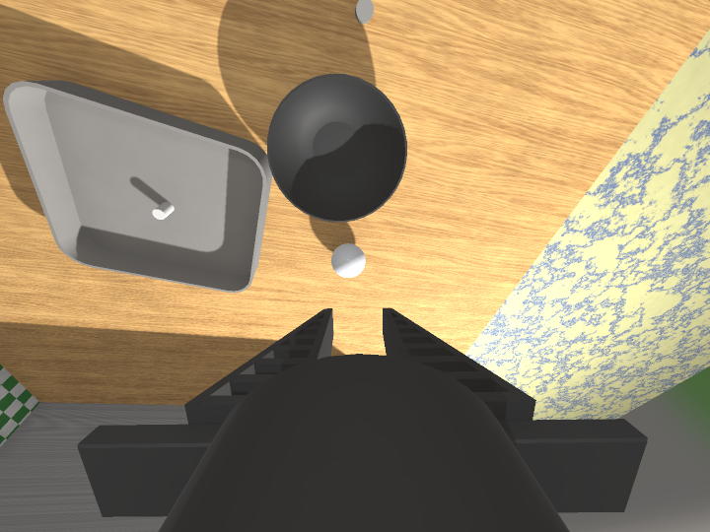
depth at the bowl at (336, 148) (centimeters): 40.4
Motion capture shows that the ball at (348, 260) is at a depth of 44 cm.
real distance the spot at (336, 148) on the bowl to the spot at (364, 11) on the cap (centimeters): 14.9
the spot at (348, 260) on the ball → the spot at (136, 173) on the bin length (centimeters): 34.5
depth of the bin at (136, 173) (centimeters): 38.3
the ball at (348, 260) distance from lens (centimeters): 44
